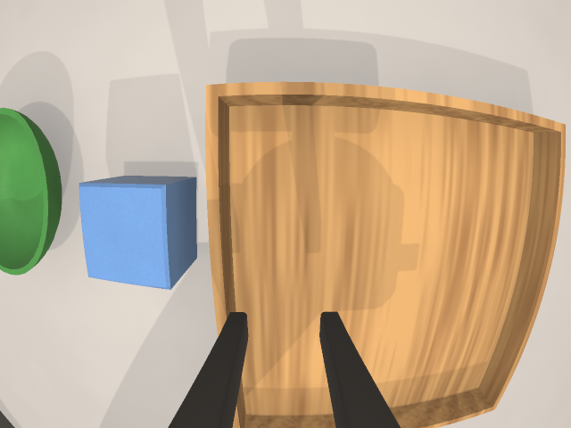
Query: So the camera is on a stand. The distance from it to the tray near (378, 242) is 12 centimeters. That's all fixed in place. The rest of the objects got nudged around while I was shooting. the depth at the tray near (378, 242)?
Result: 12 centimeters
